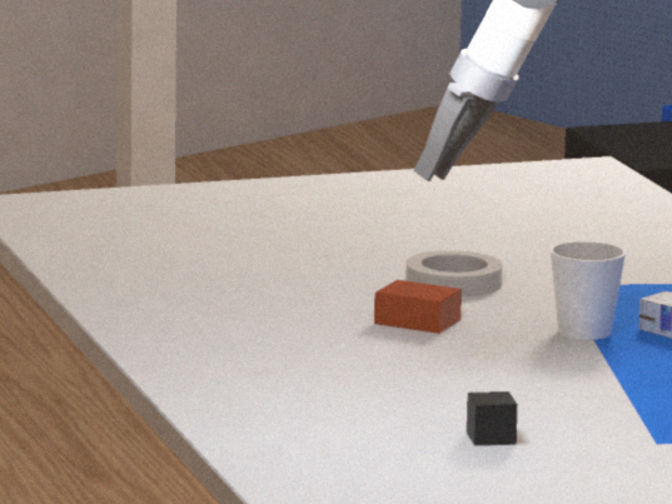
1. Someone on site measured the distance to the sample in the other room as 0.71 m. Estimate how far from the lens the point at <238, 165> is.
7.96 m.
